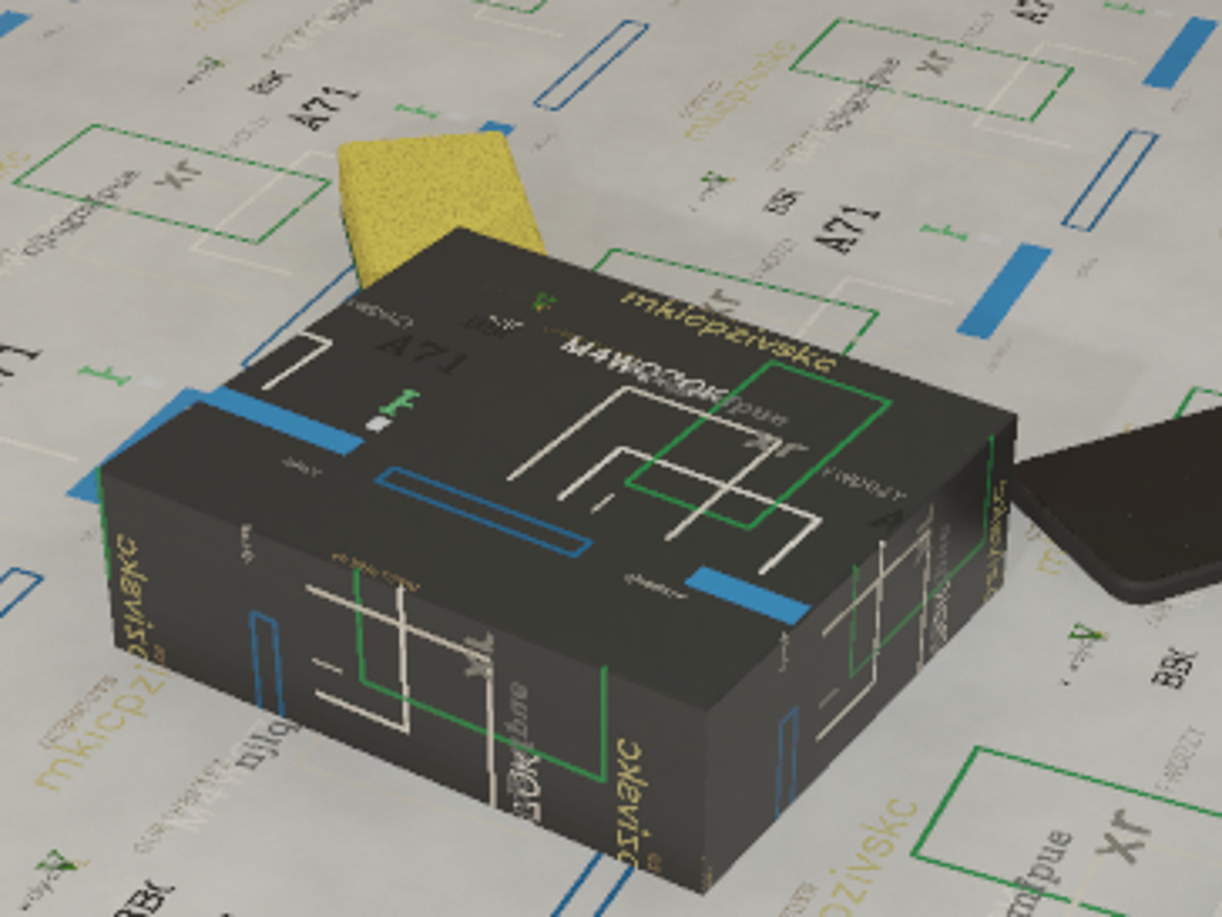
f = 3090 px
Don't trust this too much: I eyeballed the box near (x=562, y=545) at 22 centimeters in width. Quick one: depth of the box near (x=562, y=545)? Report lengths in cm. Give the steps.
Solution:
Real span ≈ 20.1 cm
Opposite edges: (223, 386), (912, 677)
Span in the image = √((912 - 223)² + (677 - 386)²) = 748 px
Distance = focal length × real span / span in the image = 3090 × 20.1 / 748 = 83.0 cm
